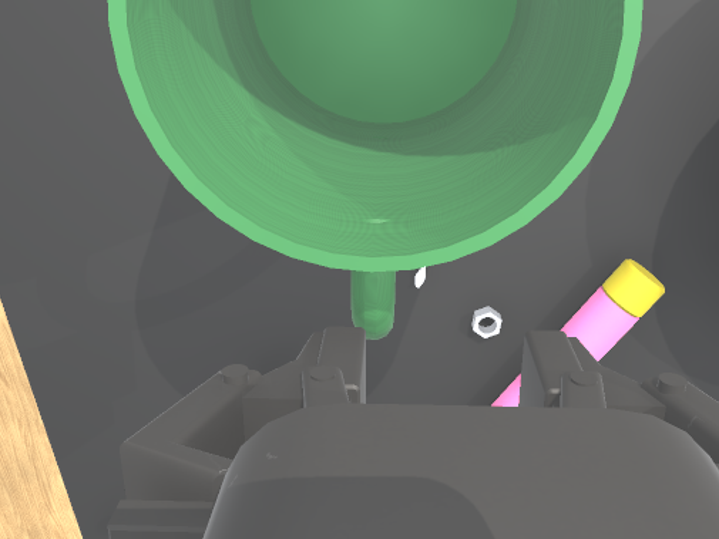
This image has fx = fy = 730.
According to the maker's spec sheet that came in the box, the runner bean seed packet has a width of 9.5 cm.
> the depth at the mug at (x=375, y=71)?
23.2 cm
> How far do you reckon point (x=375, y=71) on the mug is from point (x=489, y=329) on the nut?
10.3 cm
